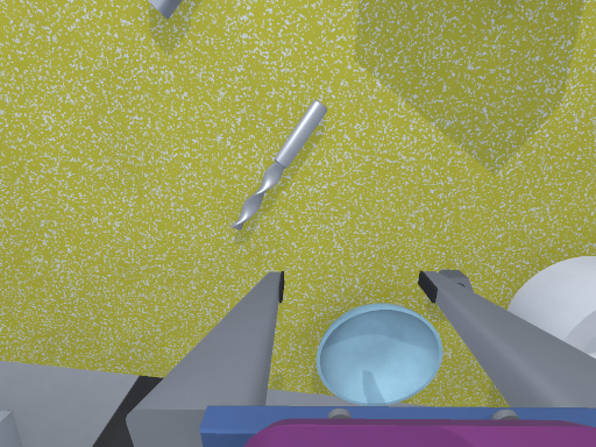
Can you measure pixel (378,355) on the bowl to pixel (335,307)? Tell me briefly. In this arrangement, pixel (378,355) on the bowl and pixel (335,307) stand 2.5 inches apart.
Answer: Straight-line distance, pixel (378,355) on the bowl to pixel (335,307): 2.5 inches.
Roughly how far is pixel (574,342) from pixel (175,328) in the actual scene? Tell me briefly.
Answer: Straight-line distance, pixel (574,342) to pixel (175,328): 12.1 inches.
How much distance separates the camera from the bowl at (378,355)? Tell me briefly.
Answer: The z-distance from the camera to the bowl at (378,355) is 9.5 inches.
